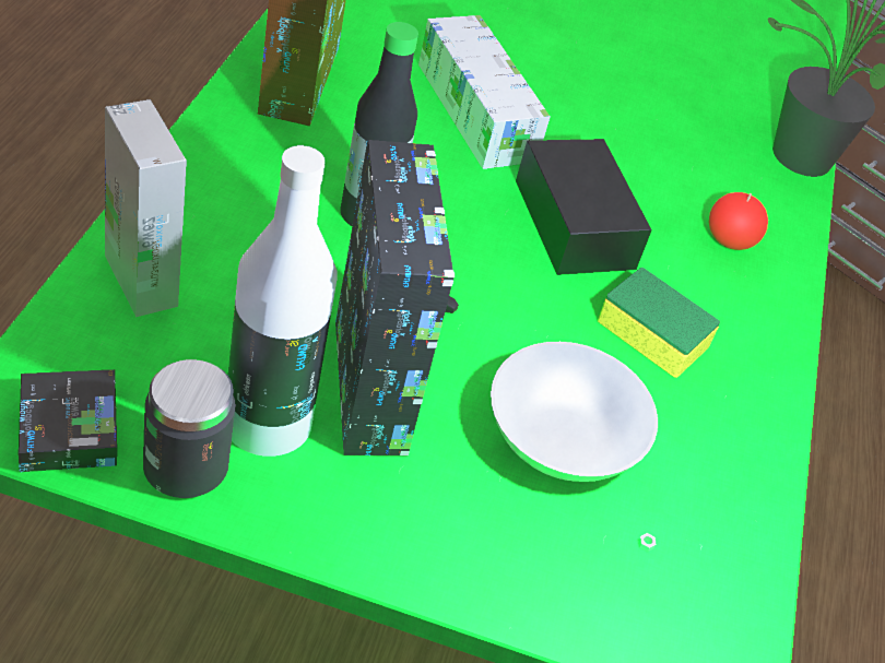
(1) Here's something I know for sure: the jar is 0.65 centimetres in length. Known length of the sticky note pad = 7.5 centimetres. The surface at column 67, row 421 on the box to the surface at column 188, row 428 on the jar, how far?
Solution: 12.9 centimetres
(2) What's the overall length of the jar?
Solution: I think there's been a mix-up: it looks like 11.5 centimetres, not 0.65 centimetres.
